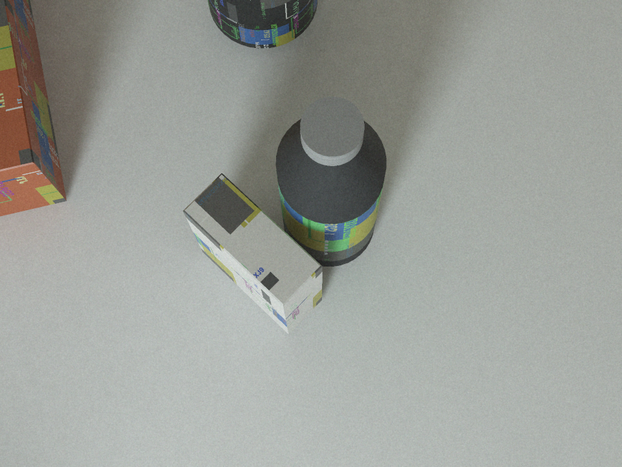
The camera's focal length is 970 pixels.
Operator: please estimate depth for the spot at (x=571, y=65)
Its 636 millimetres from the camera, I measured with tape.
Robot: 636 millimetres.
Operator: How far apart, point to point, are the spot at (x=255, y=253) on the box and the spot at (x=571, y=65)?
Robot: Straight line: 266 millimetres.
